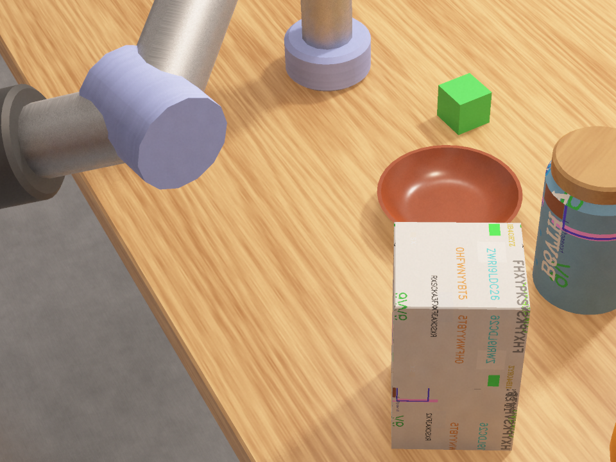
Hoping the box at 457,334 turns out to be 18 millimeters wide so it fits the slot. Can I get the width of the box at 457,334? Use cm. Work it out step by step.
Depth ≈ 70.8 cm
Endpoints: (392, 334), (526, 337)
Size in the image = √((526 − 392)² + (337 − 334)²) = 134 px
Focal length ≈ 1240 px
Real size = depth × size in the image ÷ focal length = 70.8 × 134 ÷ 1240 = 7.7 cm
